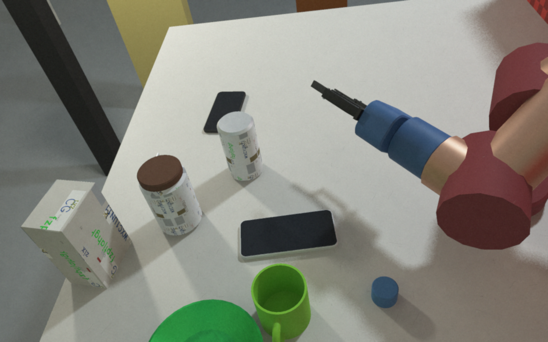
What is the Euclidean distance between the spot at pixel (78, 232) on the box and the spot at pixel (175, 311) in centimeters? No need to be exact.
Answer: 18 centimetres
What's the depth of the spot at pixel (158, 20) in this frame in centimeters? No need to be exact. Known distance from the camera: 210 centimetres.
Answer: 210 centimetres
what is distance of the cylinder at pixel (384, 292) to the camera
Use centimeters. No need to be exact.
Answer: 59 centimetres
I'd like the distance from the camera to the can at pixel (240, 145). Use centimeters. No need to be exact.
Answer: 75 centimetres
